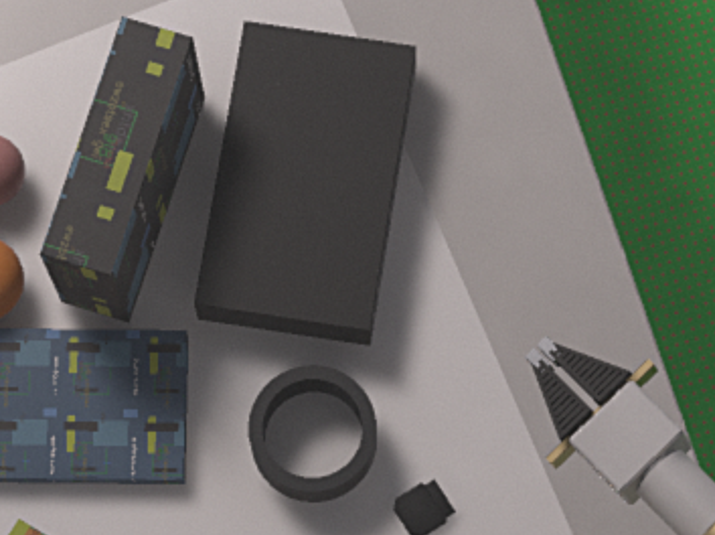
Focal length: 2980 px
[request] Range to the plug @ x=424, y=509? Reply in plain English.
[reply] The camera is 2.27m from the plug @ x=424, y=509.
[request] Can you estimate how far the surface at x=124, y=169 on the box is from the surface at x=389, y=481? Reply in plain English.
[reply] They're about 0.32m apart.
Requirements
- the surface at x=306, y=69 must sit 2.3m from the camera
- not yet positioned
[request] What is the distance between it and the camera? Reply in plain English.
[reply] The camera is 2.31m from the surface at x=306, y=69.
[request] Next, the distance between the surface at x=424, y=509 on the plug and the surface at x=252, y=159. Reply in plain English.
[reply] Just about 0.3m.
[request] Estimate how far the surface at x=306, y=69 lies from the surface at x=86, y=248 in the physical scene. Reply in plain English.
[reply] It's about 0.25m.
